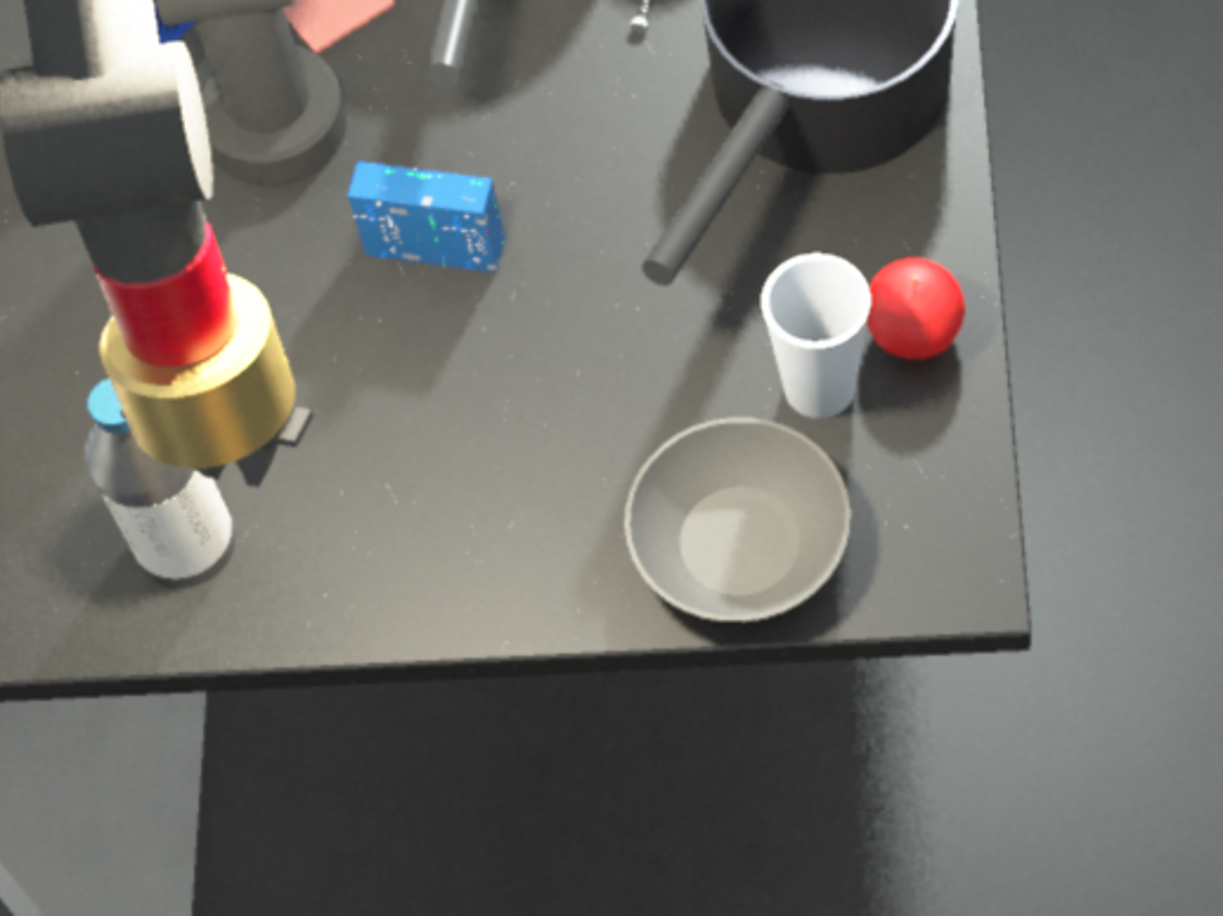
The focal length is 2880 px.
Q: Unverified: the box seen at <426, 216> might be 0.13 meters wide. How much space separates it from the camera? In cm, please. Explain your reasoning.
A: Actual span ≈ 9.8 cm
Edge pixels: (351, 207), (502, 226)
Span in pixels = √((502 - 351)² + (226 - 207)²) = 152 px
Distance from the camera = focal length · actual span / span in pixels = 2880 · 9.8 / 152 = 185.7 cm
